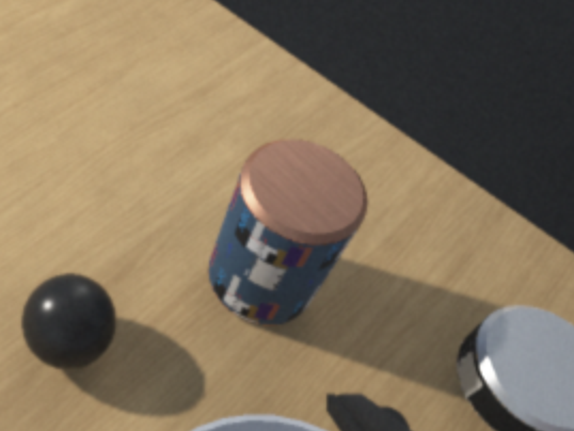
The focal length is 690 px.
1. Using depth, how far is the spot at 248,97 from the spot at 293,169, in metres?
approximately 0.198 m
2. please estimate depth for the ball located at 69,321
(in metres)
approximately 0.372 m
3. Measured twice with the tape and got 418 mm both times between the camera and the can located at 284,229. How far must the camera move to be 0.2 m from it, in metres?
0.218 m
